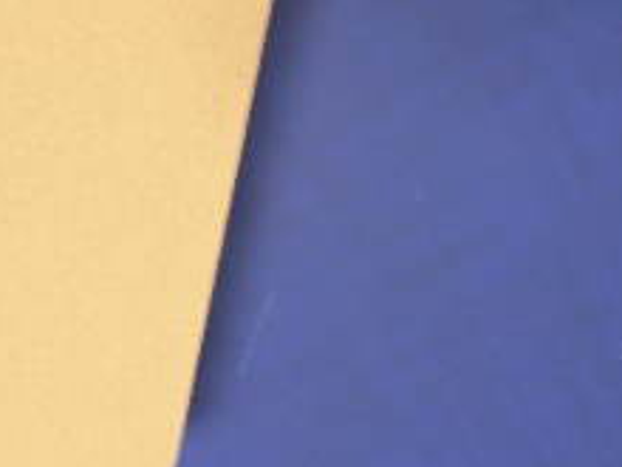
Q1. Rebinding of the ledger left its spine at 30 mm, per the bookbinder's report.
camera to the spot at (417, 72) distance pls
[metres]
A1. 0.21 m

